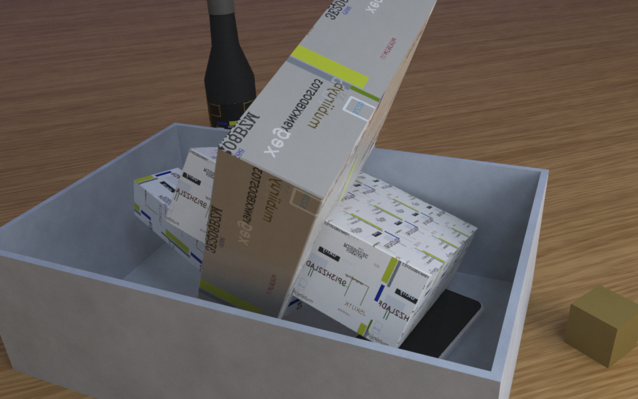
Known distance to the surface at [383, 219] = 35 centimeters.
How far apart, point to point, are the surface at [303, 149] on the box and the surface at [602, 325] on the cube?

23.9 centimeters

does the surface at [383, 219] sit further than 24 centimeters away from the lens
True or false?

True

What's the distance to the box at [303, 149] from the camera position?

24.4 centimeters

